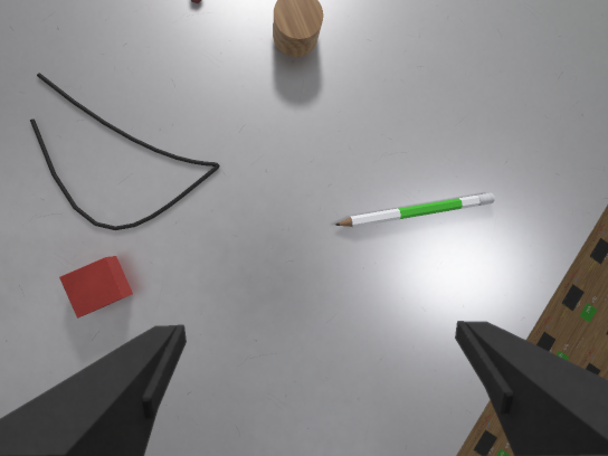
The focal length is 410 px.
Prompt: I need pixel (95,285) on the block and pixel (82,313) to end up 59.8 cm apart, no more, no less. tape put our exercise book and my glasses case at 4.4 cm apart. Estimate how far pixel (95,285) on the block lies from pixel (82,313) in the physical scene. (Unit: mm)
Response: I'd say 22 millimetres.

